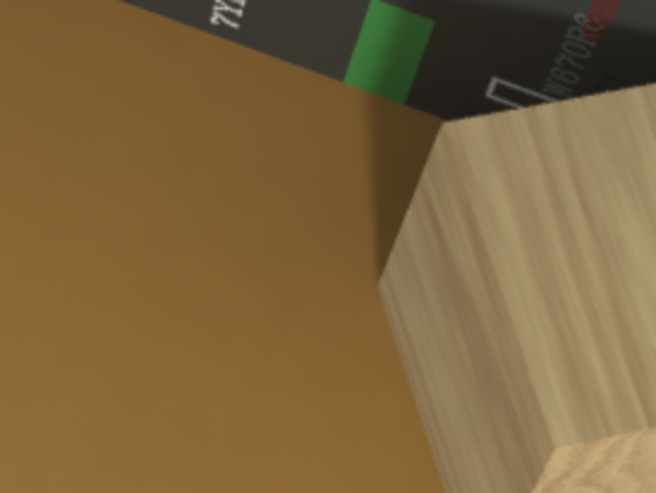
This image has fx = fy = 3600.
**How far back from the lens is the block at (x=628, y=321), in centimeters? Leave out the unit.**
39.1

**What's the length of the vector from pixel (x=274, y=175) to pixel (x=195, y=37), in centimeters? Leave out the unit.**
2.1

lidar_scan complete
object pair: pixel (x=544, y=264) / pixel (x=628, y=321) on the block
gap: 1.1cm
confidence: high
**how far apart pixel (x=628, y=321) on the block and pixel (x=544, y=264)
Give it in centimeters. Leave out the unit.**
1.1

